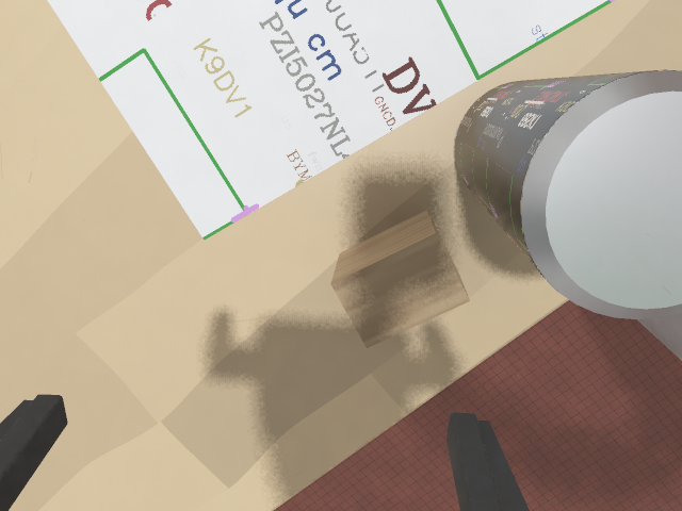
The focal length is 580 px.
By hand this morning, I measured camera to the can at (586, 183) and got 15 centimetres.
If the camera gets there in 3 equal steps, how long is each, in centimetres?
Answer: 5 centimetres.
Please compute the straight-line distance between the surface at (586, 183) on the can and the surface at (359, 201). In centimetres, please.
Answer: About 19 centimetres.
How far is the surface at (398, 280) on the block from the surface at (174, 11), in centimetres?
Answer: About 18 centimetres.
